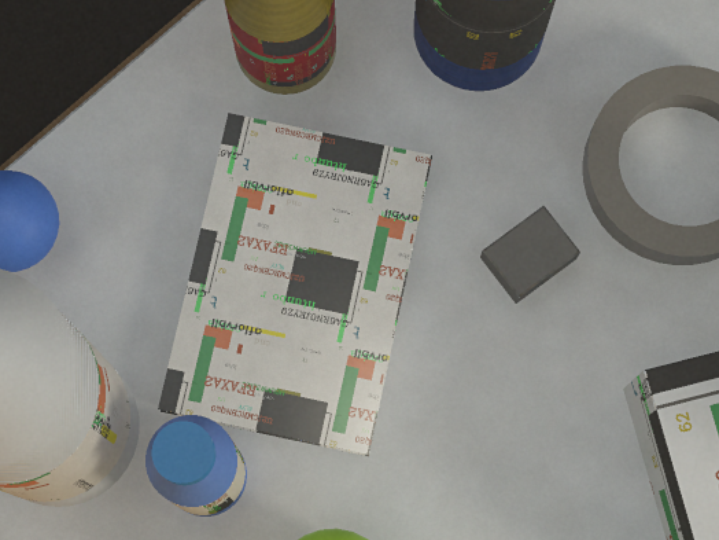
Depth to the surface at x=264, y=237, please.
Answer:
About 986 mm.
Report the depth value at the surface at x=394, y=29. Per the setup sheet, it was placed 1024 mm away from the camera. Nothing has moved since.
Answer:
1024 mm.
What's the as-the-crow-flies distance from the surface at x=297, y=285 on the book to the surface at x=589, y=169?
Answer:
About 176 mm.
